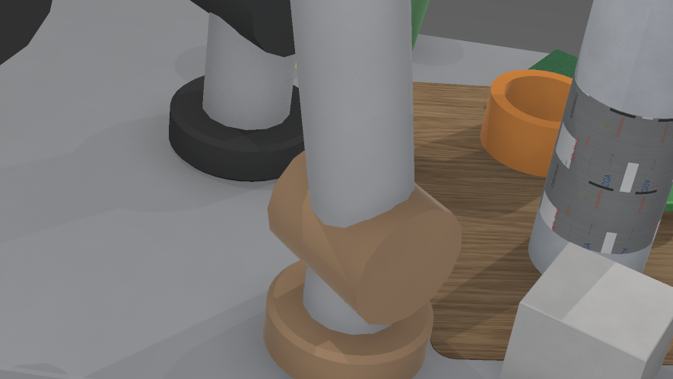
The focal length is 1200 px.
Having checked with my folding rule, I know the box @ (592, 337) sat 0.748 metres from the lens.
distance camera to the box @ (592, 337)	0.748 metres.
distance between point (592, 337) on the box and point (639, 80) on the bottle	0.173 metres.
